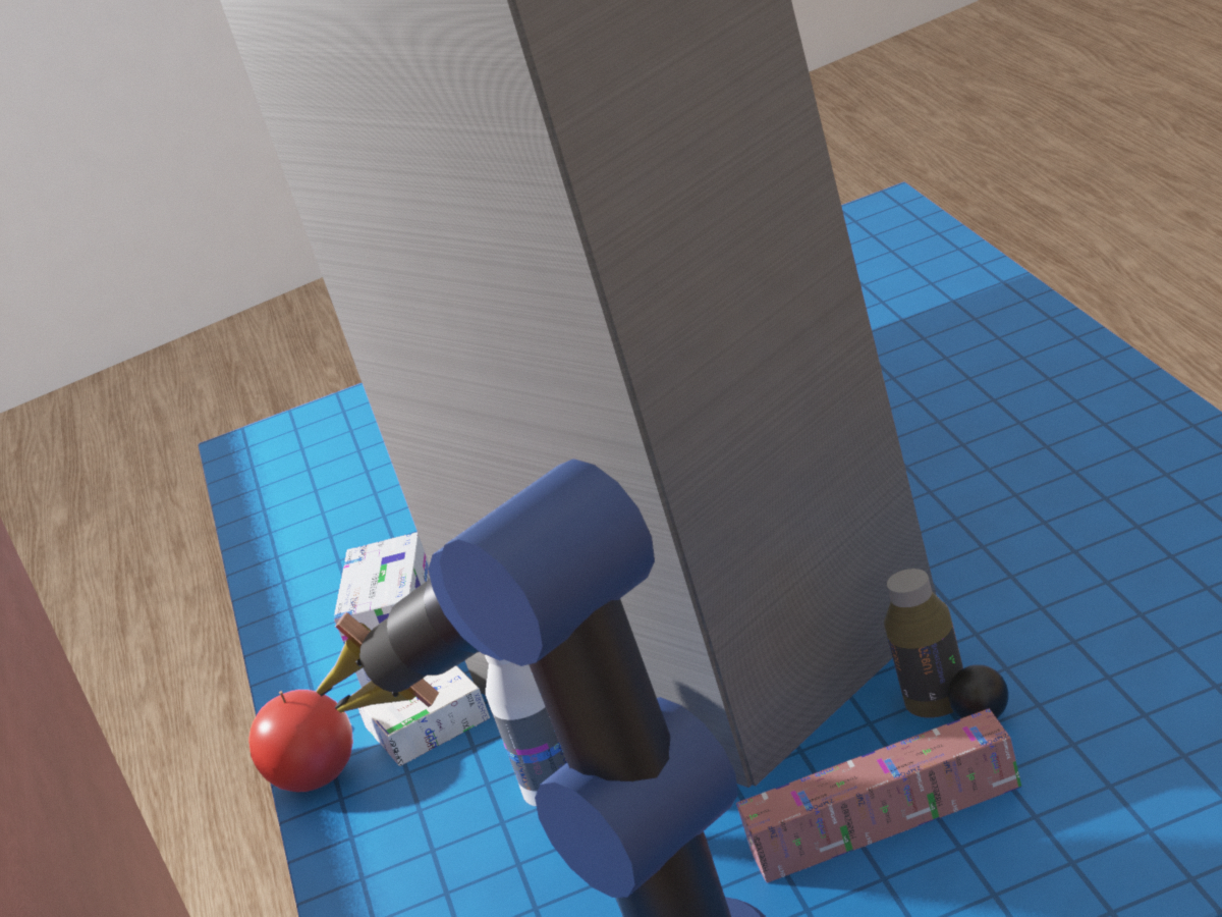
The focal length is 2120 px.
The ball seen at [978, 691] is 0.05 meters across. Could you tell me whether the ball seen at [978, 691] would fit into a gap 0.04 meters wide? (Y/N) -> N.
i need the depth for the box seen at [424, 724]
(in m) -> Seen from the camera, the box seen at [424, 724] lies at a depth of 2.03 meters.
